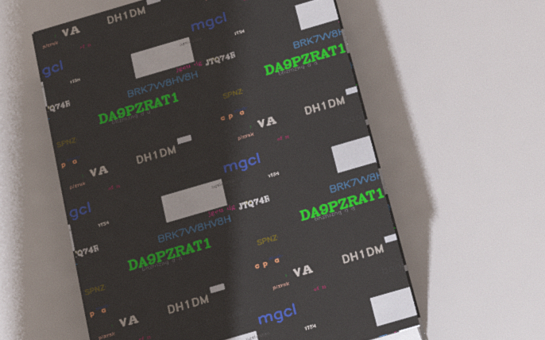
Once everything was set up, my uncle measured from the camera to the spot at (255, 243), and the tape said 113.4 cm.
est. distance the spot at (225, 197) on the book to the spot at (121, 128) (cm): 6.1
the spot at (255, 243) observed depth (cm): 113.4
